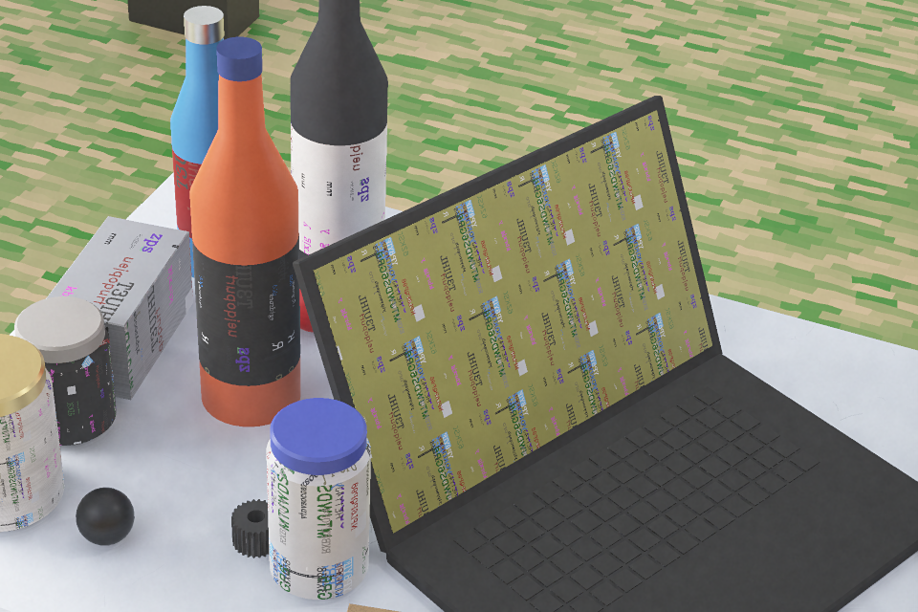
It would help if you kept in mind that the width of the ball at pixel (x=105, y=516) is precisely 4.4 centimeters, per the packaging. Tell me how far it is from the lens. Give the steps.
Physical span = 4.4 cm (given)
Opposite edges: (84, 537), (126, 495)
Apparent span = √((126 - 84)² + (537 - 495)²) = 59 px
Focal length ≈ 1790 px
Depth = focal length × physical span / apparent span = 1790 × 4.4 / 59 = 133.5 cm
